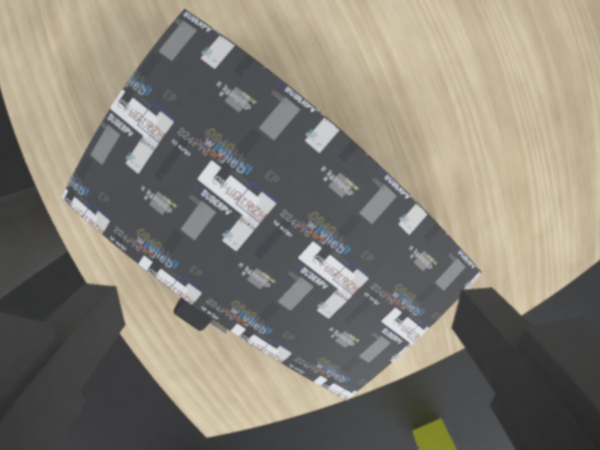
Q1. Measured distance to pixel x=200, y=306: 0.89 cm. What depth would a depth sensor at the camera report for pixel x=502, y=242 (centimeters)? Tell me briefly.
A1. 22 cm or so.

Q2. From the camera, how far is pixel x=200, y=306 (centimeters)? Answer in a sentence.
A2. That 0.89 cm doesn't fit this picture. I'd estimate 15.5 cm.

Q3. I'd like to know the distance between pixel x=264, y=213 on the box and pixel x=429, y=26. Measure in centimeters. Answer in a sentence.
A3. They're about 16.2 cm apart.

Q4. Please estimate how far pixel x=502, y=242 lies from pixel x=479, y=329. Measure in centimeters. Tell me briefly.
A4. About 18.6 cm apart.

